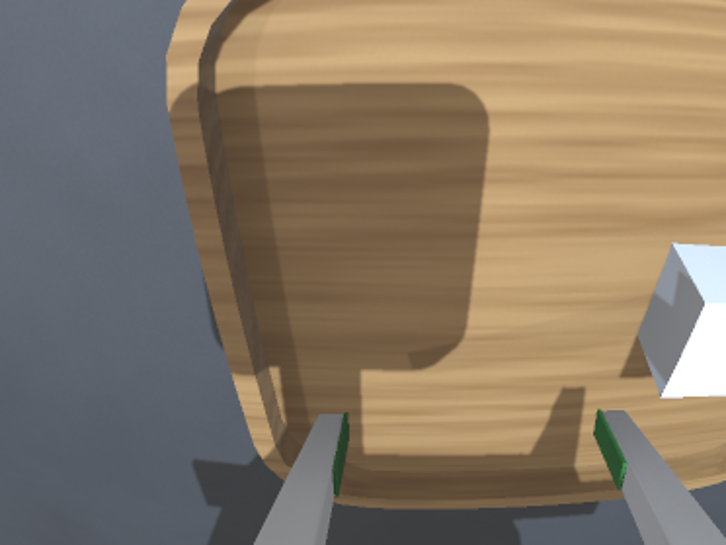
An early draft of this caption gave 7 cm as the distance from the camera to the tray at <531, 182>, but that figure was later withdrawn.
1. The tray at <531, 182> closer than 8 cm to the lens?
No
